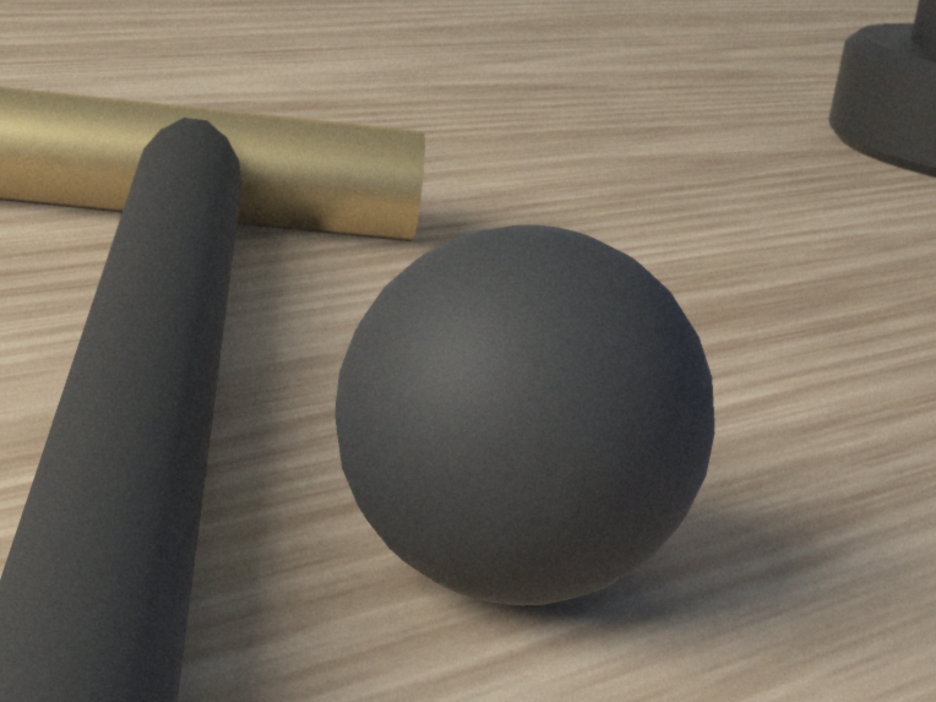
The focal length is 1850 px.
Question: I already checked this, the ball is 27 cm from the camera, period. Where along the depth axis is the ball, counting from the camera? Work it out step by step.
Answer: Depth ≈ 27.0 cm (given)
So the depth is 27.0 cm.
